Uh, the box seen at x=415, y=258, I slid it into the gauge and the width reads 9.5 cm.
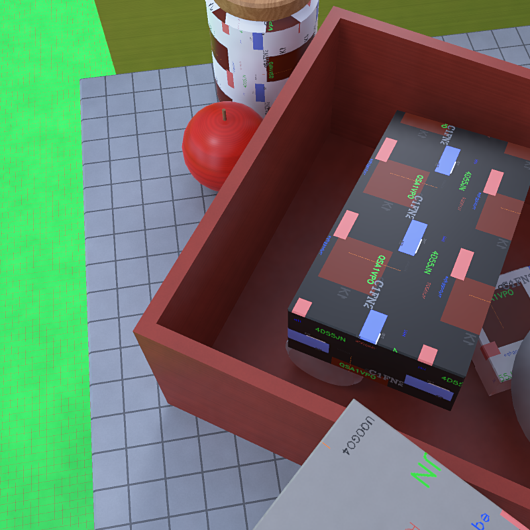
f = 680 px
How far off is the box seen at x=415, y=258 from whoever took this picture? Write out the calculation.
Actual size = 9.5 cm (as stated)
Opposite edges: (333, 226), (497, 281)
Size in pixels = √((497 - 333)² + (281 - 226)²) = 173 px
Depth = focal length × actual size / size in pixels = 680 × 9.5 / 173 = 37.3 cm
